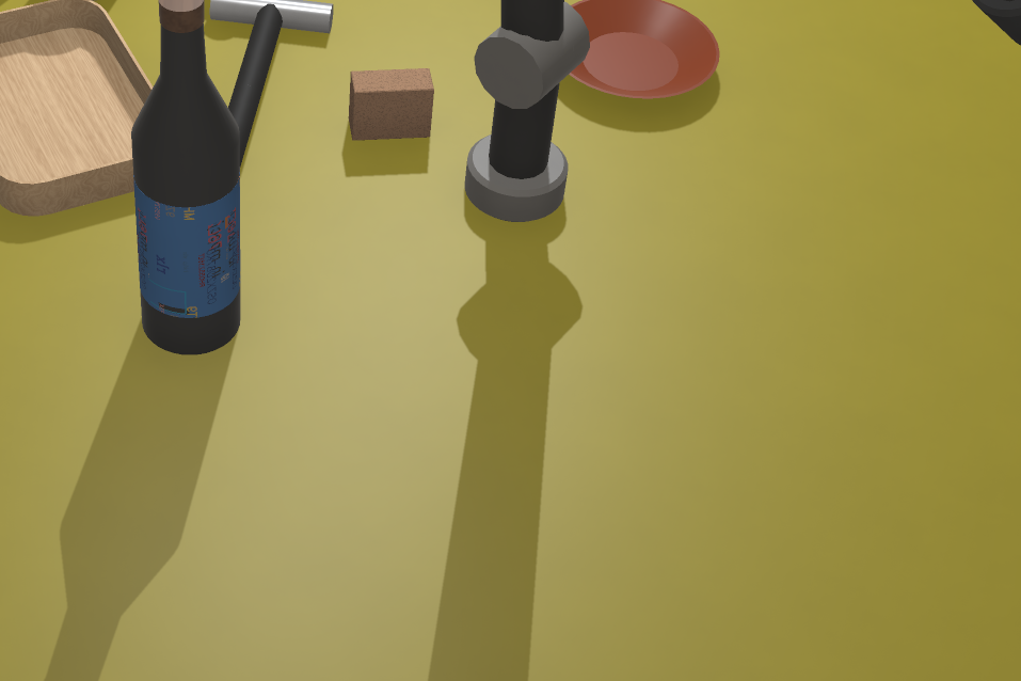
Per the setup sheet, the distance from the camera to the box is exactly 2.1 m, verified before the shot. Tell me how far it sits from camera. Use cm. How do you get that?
Depth ≈ 210.0 cm (your figure)
No estimate is needed, so the answer is 210.0 cm.
